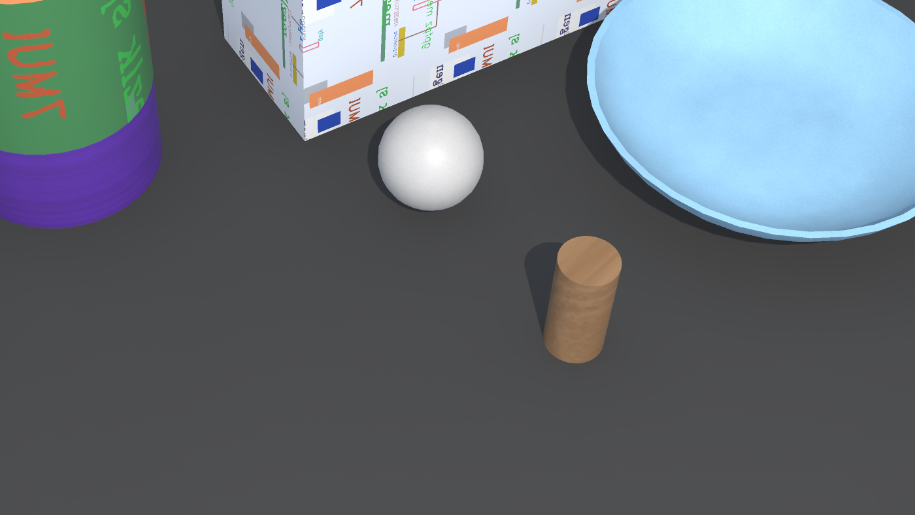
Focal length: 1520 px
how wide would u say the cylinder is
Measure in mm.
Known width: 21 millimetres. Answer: 21
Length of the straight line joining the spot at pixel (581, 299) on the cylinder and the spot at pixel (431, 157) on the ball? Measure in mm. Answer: 81
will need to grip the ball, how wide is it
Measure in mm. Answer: 38
